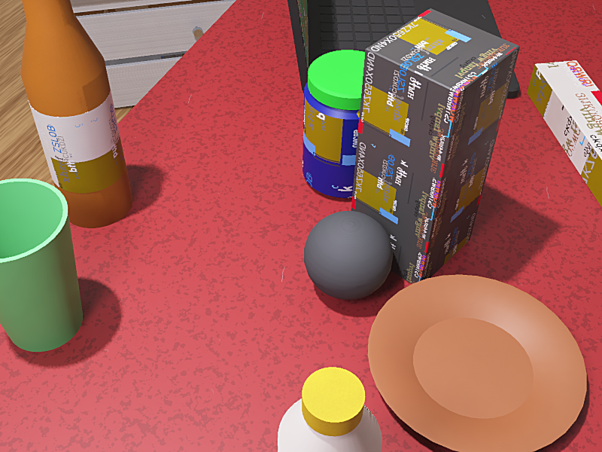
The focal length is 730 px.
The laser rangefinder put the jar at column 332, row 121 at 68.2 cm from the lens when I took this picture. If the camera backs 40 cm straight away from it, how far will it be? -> 108.2 cm
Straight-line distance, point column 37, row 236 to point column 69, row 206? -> Roughly 9.5 cm
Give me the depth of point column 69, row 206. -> Roughly 70.5 cm
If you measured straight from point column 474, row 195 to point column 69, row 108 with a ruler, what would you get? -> Roughly 36.3 cm
